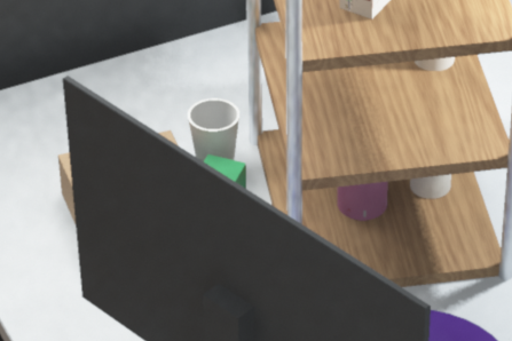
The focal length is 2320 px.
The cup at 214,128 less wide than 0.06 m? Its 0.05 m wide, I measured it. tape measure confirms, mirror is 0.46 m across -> Yes
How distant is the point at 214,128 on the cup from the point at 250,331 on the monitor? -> 0.52 m
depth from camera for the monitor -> 2.06 m
